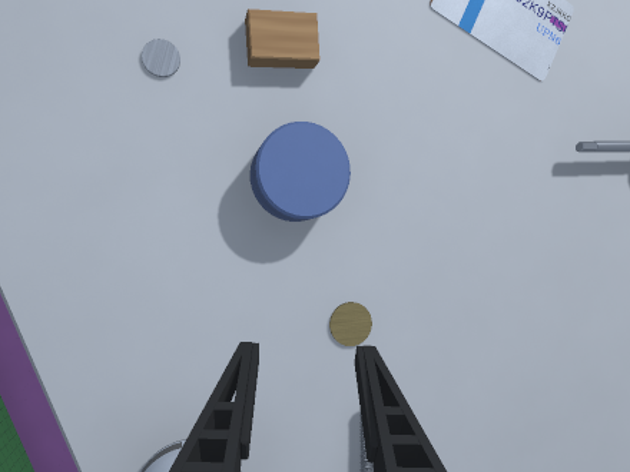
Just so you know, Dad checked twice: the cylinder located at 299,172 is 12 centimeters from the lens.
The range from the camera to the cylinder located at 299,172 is 12 centimeters.
